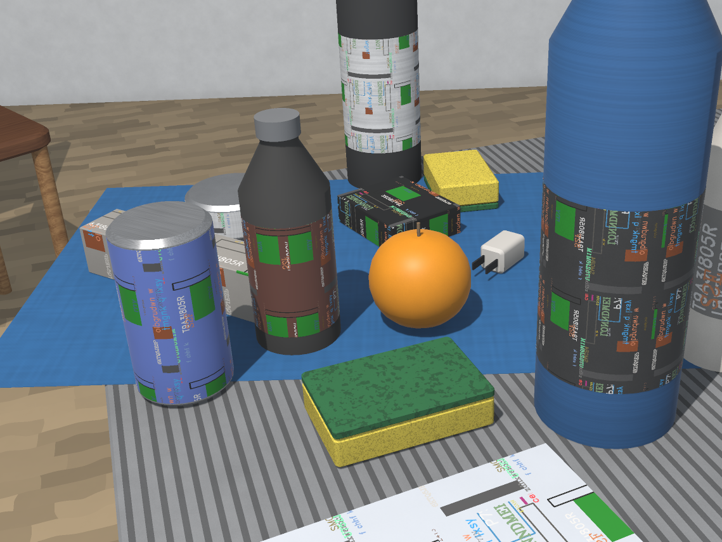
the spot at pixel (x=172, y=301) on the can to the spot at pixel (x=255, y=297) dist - 91 mm
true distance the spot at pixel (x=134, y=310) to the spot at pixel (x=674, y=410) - 338 mm
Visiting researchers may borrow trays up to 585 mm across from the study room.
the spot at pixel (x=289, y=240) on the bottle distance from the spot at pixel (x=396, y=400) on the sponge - 134 mm
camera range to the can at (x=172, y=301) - 566 mm
